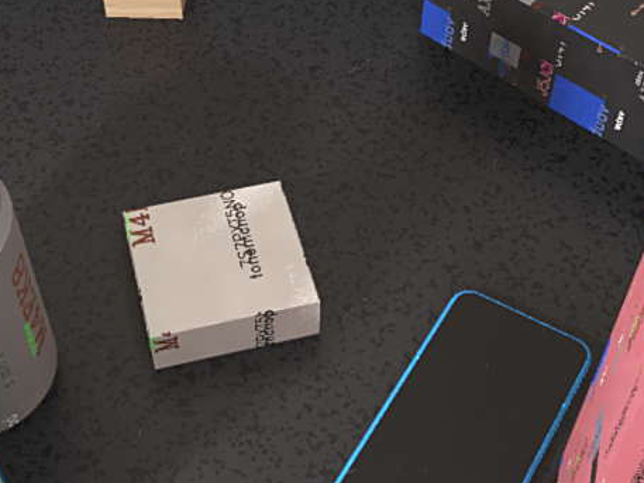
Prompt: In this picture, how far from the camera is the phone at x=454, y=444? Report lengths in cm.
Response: 50

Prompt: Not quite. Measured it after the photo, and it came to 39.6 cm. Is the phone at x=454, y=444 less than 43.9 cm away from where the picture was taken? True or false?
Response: True.

